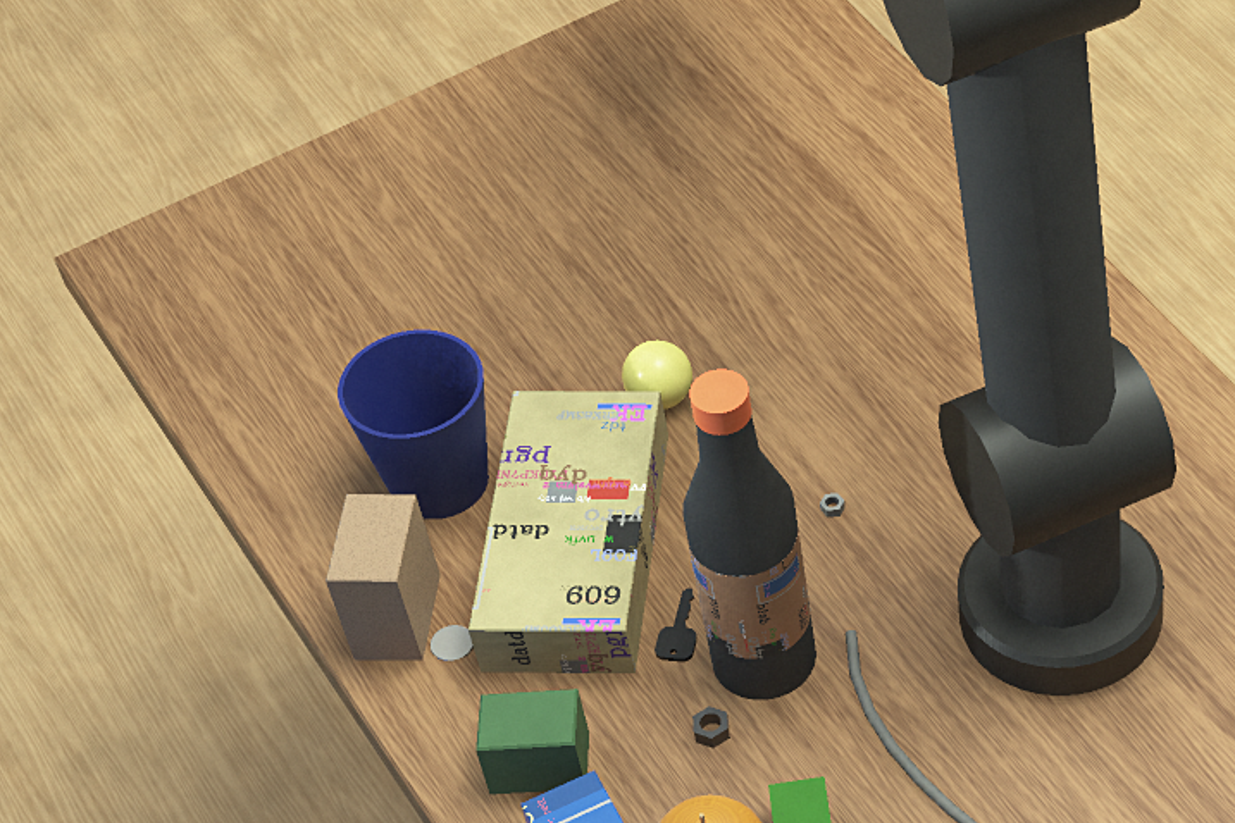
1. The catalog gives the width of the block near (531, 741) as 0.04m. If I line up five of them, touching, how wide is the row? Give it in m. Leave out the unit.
0.2
